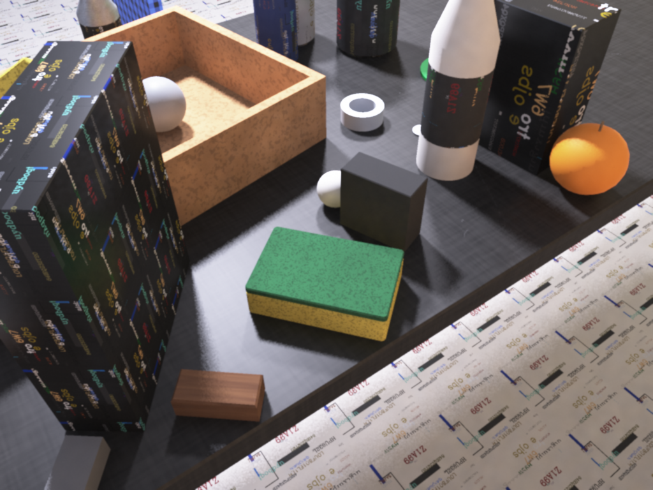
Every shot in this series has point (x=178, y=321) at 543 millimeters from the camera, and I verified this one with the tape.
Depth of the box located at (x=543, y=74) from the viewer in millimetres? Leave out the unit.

619

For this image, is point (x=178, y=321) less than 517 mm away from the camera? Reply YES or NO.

NO

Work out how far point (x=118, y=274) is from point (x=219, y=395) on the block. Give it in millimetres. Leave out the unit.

128

